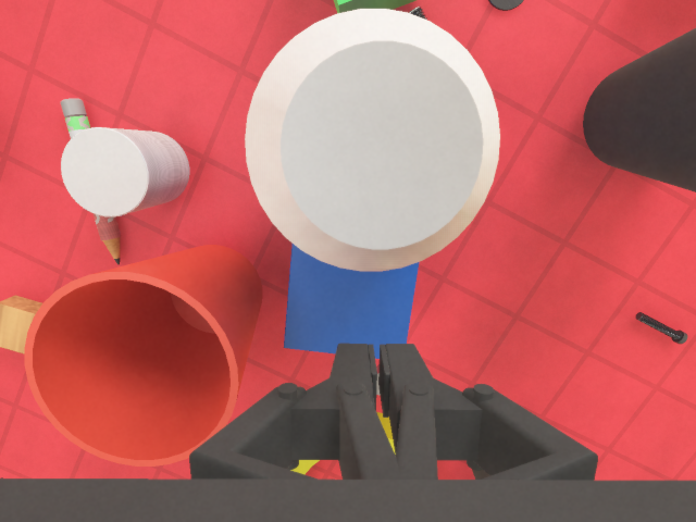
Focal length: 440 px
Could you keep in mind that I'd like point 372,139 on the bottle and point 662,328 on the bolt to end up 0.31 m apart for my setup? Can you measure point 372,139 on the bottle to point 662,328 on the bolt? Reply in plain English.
0.269 m or so.
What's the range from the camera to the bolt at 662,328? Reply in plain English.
The bolt at 662,328 sits about 0.258 m away.
